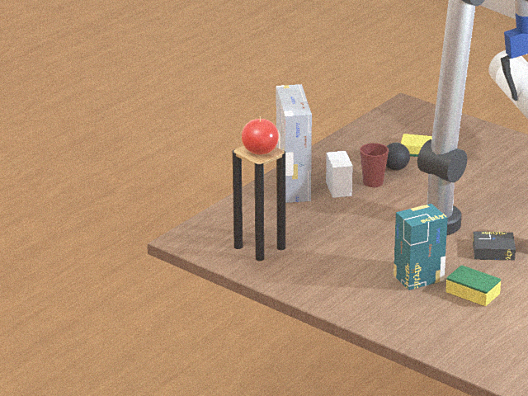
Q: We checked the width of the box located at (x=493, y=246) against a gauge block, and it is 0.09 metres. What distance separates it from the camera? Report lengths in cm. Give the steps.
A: Actual span = 9.0 cm (as stated)
Edge pixels: (472, 245), (514, 246)
Span in pixels = sqrt((514 - 472)**2 + (246 - 245)**2) = 42 px
Focal length ~ 1690 px
Depth = focal length * actual span / span in pixels = 1690 * 9.0 / 42 = 362.1 cm
